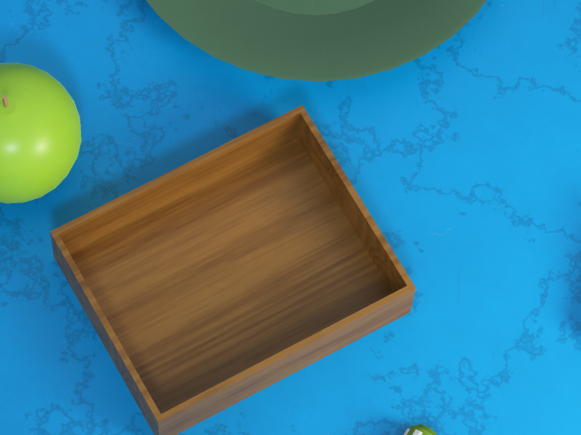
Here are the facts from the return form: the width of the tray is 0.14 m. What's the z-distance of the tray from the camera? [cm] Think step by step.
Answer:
True size ≈ 14.0 cm (from the question)
Edge pixels: (101, 339), (362, 202)
Size in pixels = √((362 - 101)² + (339 - 202)²) = 295 px
Focal length ≈ 2400 px
Depth = focal length × true size / size in pixels = 2400 × 14.0 / 295 = 113.9 cm
